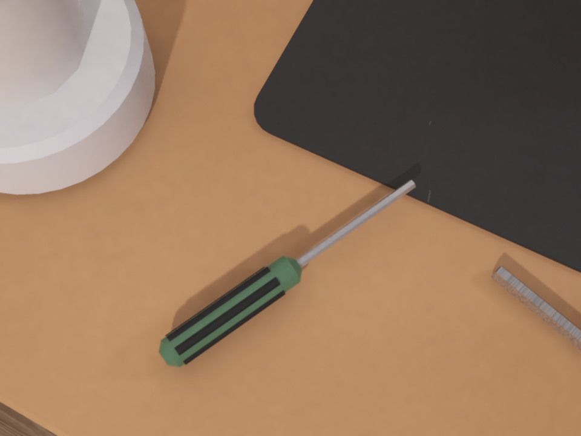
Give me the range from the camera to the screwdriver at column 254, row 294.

Maybe 28.6 cm.

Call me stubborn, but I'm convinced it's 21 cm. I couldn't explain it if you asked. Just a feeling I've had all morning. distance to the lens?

28.6 cm from the camera.

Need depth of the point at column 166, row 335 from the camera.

28.7 cm.

